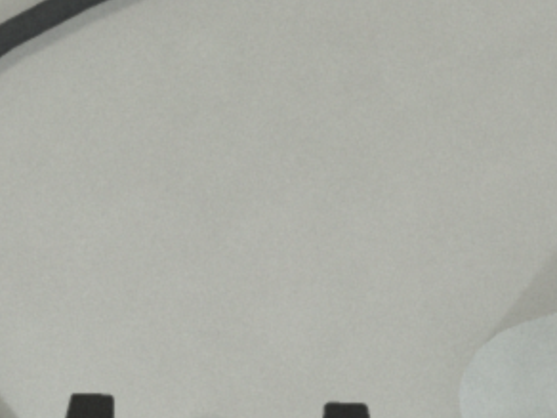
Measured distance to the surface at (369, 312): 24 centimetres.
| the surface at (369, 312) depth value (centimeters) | 24 |
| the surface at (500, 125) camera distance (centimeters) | 22 |
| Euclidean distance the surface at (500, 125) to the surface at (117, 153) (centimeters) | 9 |
